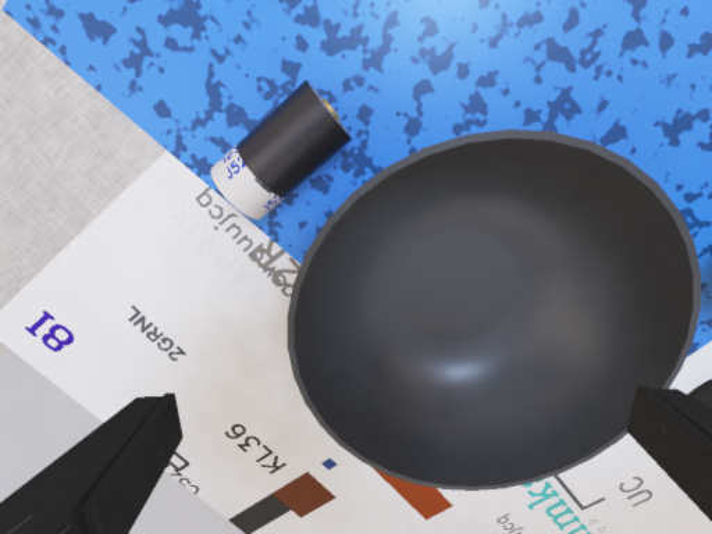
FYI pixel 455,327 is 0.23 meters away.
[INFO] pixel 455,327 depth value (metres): 0.23
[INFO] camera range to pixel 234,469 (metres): 0.277
